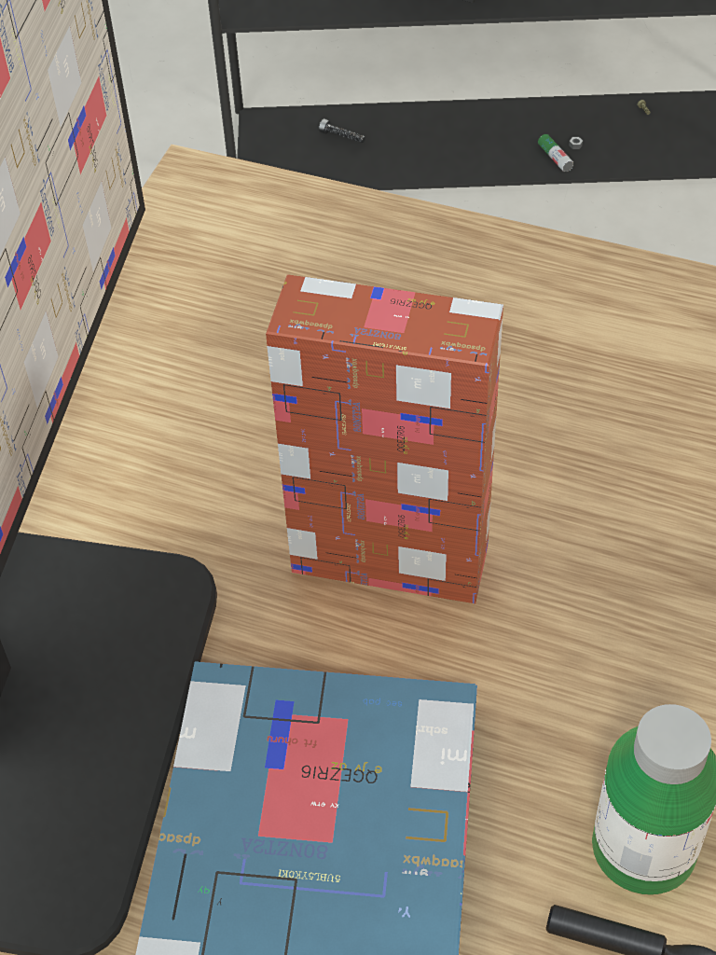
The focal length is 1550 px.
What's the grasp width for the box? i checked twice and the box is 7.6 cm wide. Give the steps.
Actual size ≈ 7.6 cm (as stated)
No estimate is needed, so the answer is 7.6 cm.
